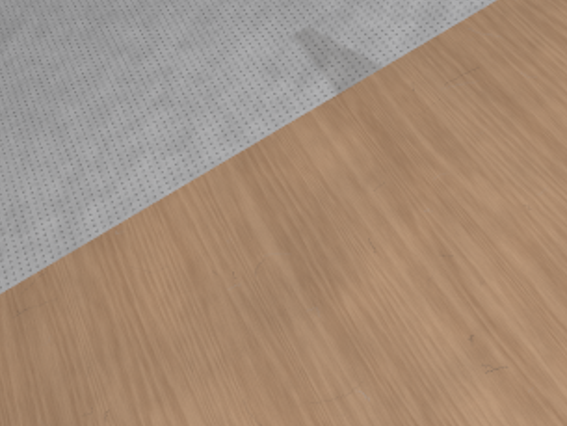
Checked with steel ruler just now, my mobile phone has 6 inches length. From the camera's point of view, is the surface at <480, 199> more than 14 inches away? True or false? false
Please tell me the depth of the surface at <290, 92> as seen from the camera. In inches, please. 61
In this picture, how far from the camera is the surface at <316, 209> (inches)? 12
